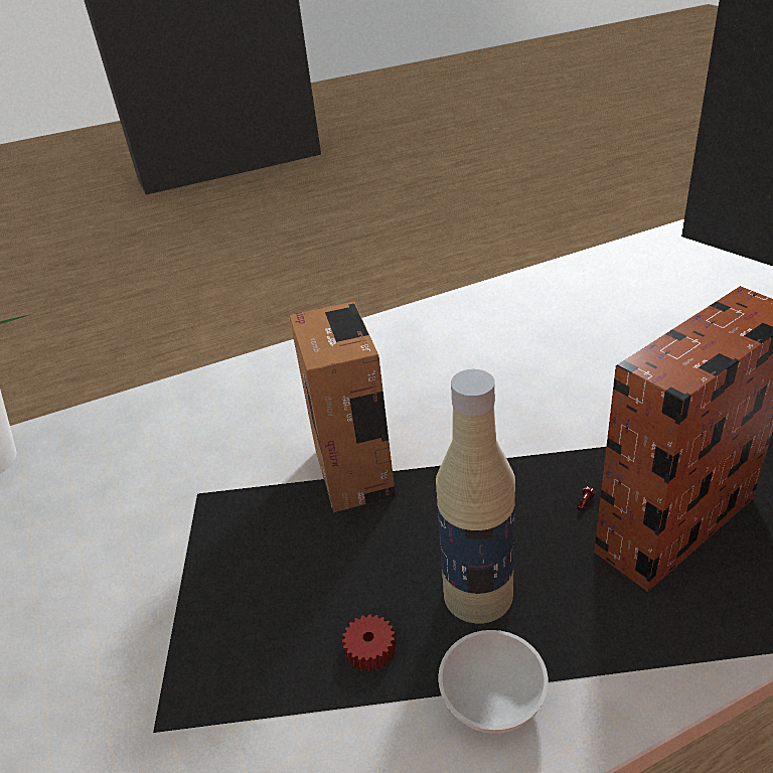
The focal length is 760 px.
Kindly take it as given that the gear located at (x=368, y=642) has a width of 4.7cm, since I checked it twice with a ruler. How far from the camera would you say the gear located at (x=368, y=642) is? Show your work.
Real span ~ 4.7 cm (your figure)
Edge pixels: (343, 647), (394, 638)
Apparent span = sqrt((394 - 343)**2 + (647 - 638)**2) = 52 px
Distance from the camera = focal length * real span / apparent span = 760 * 4.7 / 52 = 68.7 cm
